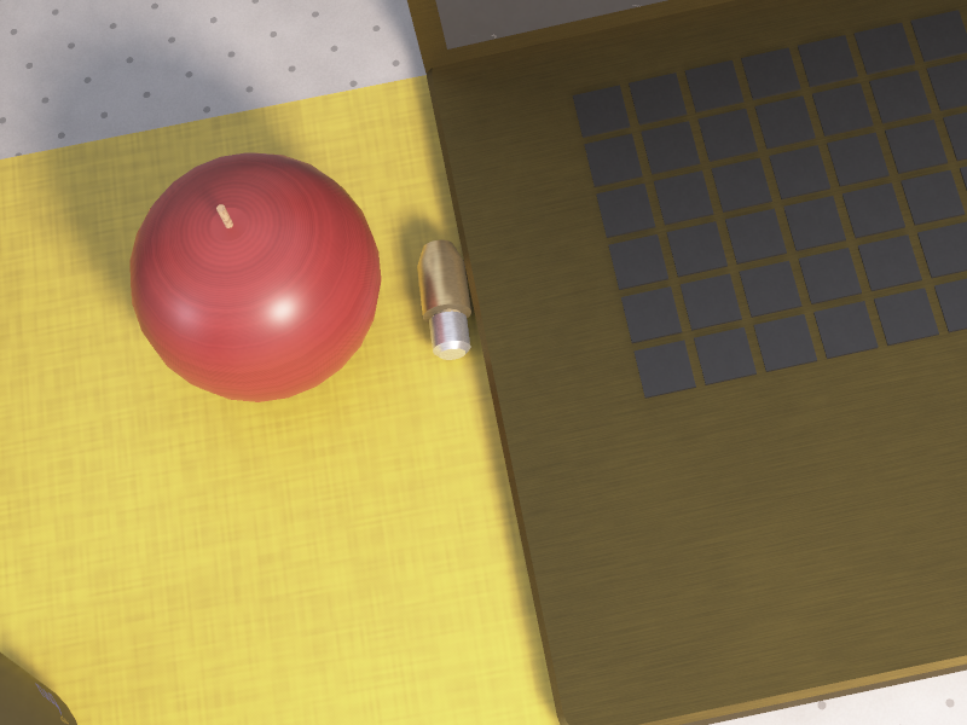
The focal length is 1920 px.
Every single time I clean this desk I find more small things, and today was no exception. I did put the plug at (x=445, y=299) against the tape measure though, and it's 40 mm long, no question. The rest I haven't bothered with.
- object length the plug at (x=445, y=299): 40 mm.
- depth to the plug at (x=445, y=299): 613 mm.
